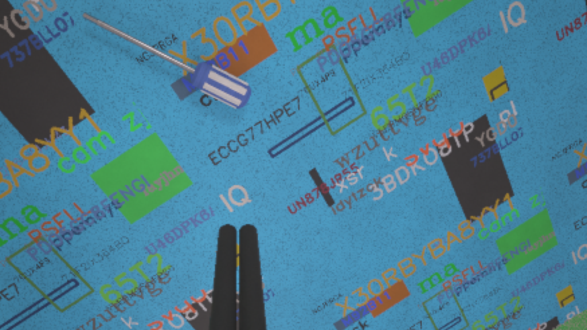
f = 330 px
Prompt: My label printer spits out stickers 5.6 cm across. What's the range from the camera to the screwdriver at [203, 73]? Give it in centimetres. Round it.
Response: 24

